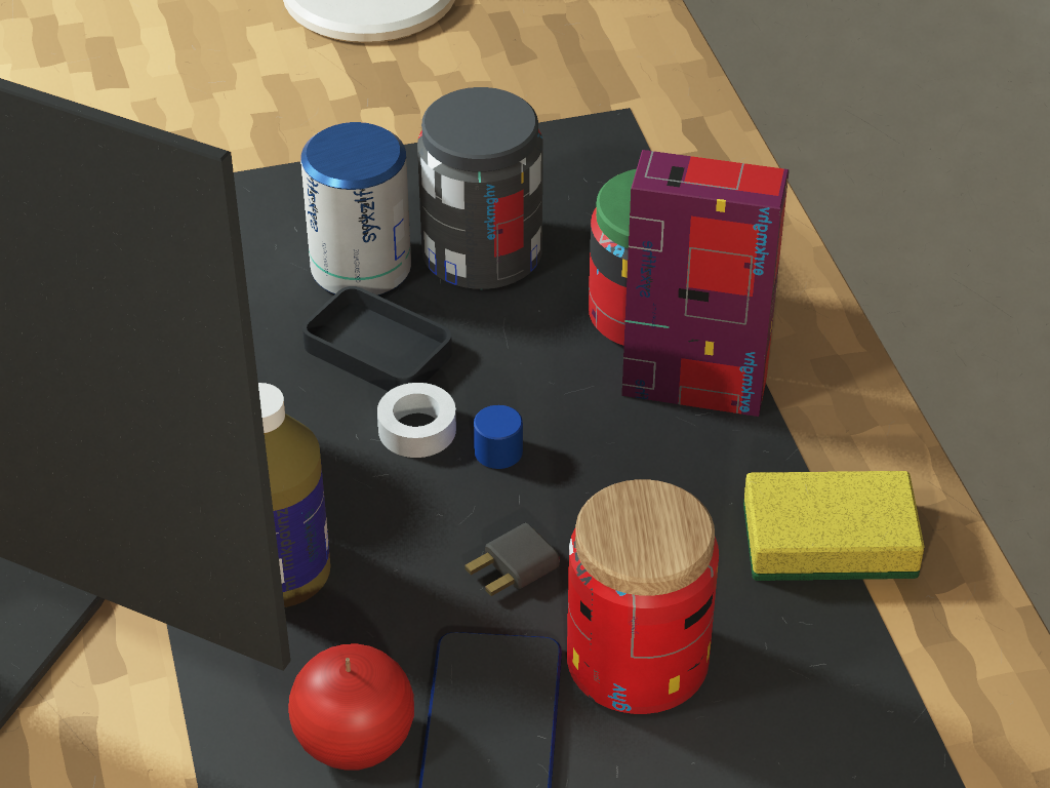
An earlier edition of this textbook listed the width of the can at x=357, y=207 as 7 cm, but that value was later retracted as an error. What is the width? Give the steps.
Distance ≈ 155.9 cm
Endpoints: (306, 211), (408, 206)
Size in pixels = √((408 - 306)² + (211 - 206)²) = 102 px
Focal length ≈ 2200 px
Real size = distance × size in pixels / focal length = 155.9 × 102 / 2200 = 7.2 cm
